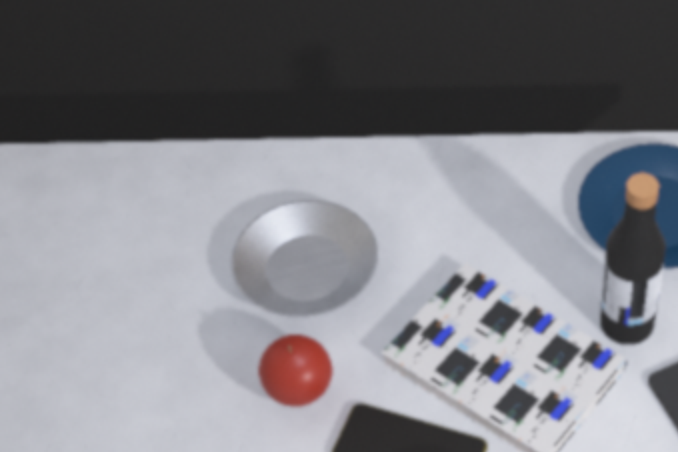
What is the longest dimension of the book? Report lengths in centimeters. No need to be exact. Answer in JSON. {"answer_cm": 22}
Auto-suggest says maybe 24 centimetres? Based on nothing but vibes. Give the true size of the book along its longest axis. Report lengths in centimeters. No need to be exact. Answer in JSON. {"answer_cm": 22}
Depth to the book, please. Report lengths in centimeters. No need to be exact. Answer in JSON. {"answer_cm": 147}
